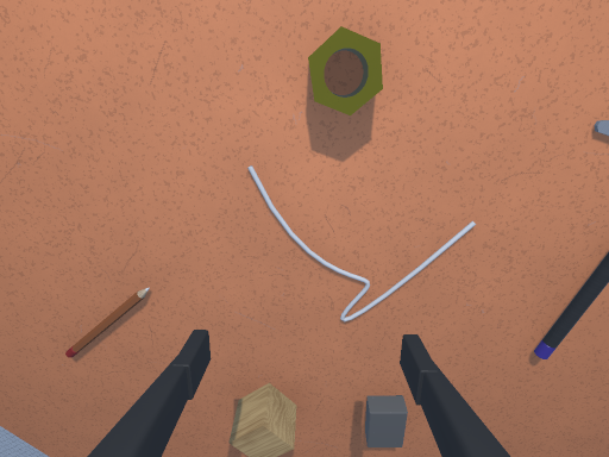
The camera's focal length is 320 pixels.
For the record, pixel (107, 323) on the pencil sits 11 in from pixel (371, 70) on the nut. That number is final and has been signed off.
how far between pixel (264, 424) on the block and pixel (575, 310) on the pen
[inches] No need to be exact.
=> 11
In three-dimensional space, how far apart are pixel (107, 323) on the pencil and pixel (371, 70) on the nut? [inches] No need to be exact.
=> 11
